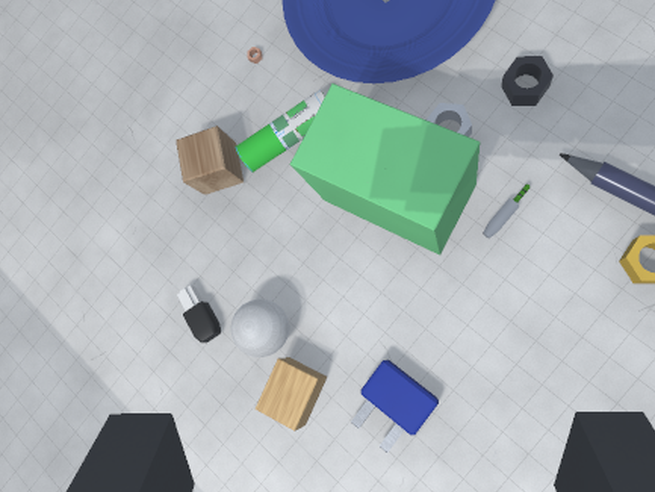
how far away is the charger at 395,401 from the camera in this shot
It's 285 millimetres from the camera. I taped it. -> 285 millimetres
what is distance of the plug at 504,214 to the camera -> 296 millimetres
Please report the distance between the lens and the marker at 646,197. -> 272 millimetres
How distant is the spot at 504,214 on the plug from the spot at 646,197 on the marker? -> 77 millimetres
